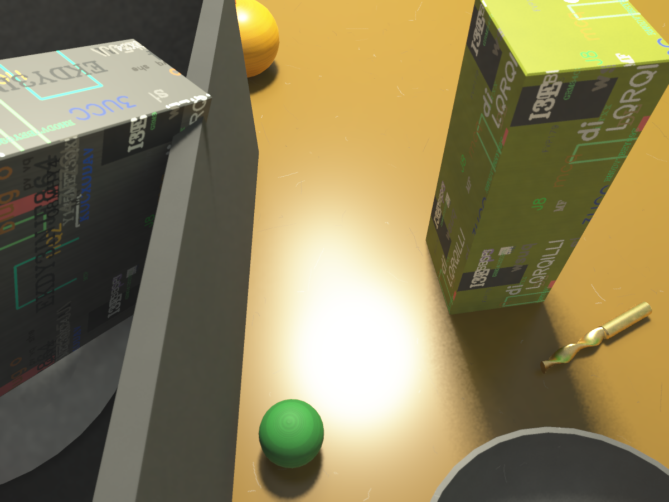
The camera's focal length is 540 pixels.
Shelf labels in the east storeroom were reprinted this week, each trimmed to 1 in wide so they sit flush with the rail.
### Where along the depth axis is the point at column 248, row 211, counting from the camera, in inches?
16.8

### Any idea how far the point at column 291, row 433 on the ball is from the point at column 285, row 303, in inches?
4.7

